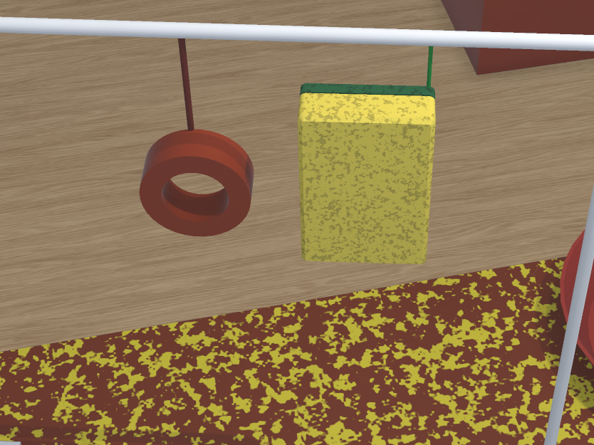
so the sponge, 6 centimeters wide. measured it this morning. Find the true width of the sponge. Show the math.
Real size ≈ 6.0 cm (from the question)
Answer: 6.0 cm
